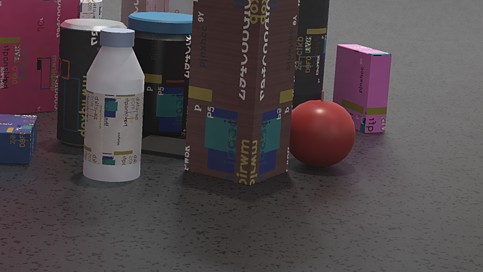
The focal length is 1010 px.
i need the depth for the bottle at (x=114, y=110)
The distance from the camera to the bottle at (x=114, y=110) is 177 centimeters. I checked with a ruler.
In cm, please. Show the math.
Depth = 177.0 cm (your figure)
Answer: 177.0 cm
